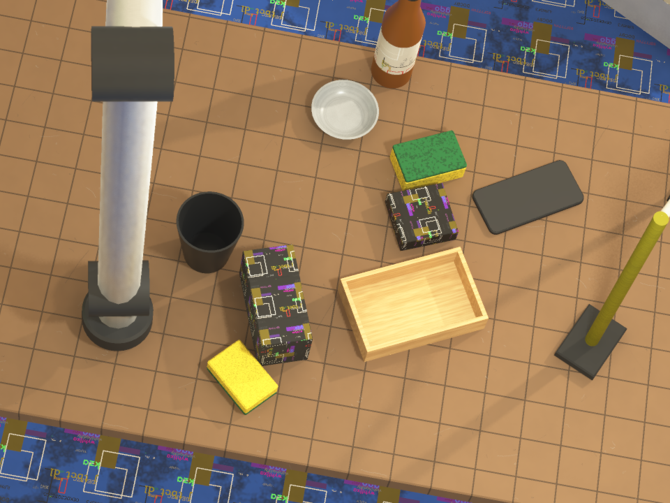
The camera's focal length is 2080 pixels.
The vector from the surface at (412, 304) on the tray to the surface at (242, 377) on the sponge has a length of 0.27 m.
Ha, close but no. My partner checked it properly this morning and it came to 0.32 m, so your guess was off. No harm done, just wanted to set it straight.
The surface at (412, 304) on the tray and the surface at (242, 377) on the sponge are 0.32 m apart.
